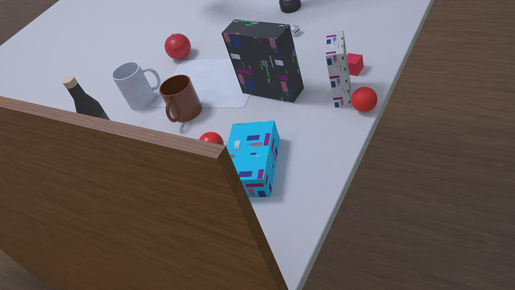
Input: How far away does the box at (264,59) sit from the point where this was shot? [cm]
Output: 109 centimetres
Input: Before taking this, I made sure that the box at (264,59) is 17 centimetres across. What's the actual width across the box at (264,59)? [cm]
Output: 17 centimetres
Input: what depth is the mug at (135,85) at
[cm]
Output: 123 centimetres
